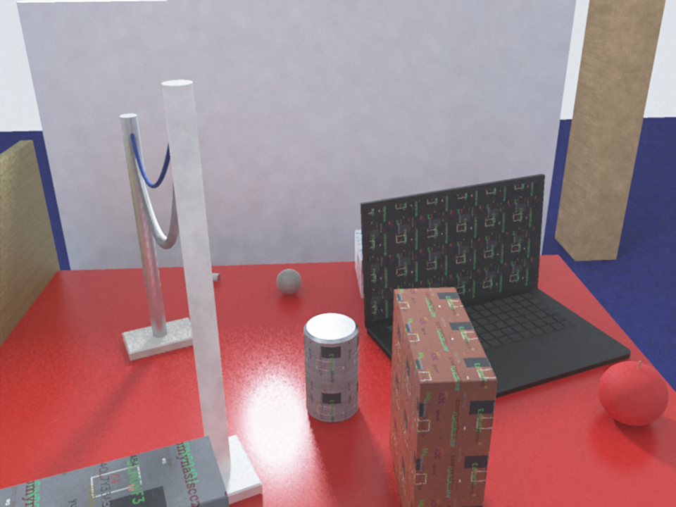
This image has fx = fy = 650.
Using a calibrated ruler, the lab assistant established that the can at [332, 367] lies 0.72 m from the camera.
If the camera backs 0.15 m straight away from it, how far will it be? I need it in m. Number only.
0.87
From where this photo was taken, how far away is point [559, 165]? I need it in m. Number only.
3.98
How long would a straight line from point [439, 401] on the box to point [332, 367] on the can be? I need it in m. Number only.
0.23
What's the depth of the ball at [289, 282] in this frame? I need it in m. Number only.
1.02
